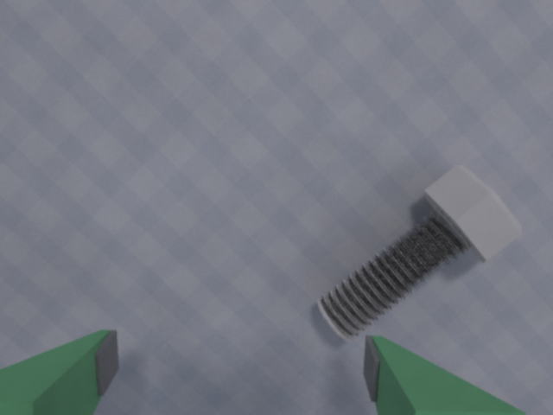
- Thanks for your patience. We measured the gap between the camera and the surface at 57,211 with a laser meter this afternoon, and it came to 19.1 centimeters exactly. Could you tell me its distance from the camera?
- 19.1 centimeters.
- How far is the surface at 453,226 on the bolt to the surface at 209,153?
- I get 9.2 centimeters.
